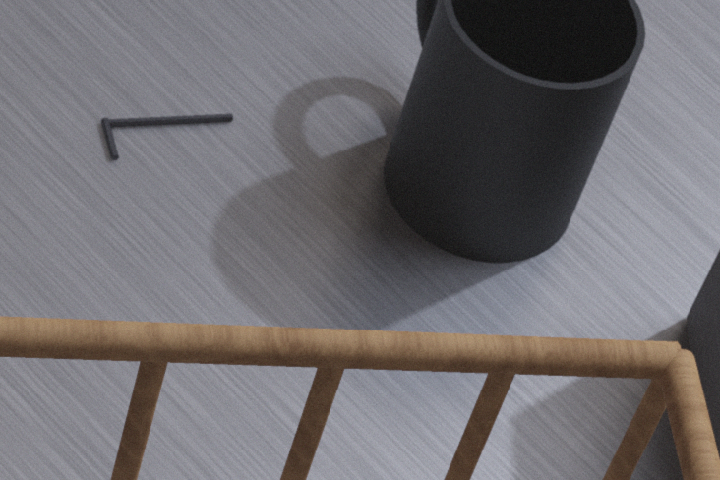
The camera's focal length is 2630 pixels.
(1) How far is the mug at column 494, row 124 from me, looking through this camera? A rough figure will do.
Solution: Maybe 97 cm.
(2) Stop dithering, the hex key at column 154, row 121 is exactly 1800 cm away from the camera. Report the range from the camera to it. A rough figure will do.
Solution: That 1800 cm doesn't fit this picture. I'd estimate 103 cm.
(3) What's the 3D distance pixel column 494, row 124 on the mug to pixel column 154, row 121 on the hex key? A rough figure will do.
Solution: 14 cm
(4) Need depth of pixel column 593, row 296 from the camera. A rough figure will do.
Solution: Roughly 103 cm from the viewpoint.
